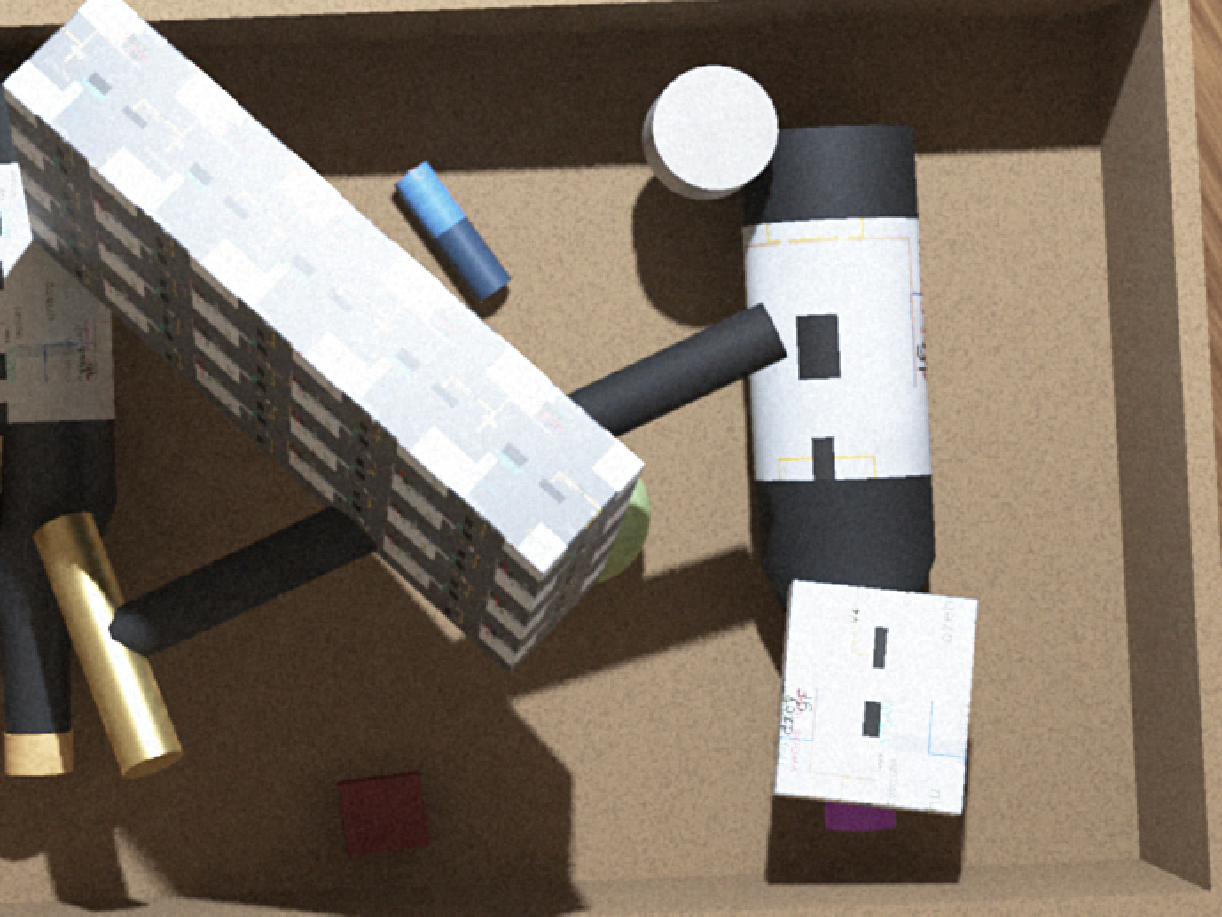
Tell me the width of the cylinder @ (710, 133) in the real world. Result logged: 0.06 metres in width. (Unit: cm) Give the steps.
Real size: about 6.0 cm (from the question)
No estimate is needed, so the answer is 6.0 cm.
